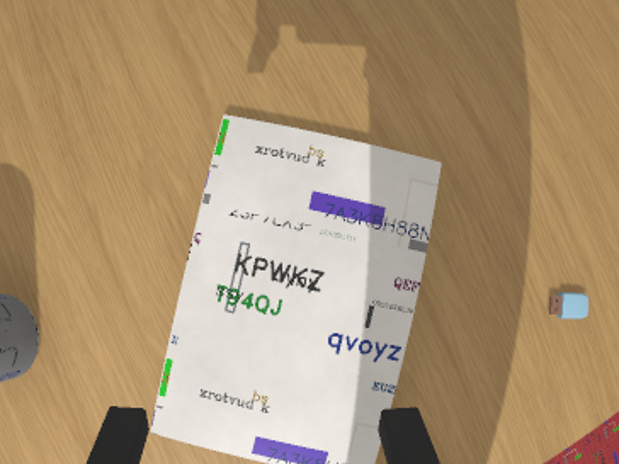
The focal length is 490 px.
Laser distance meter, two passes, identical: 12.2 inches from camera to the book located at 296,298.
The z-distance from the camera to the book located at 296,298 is 12.2 inches.
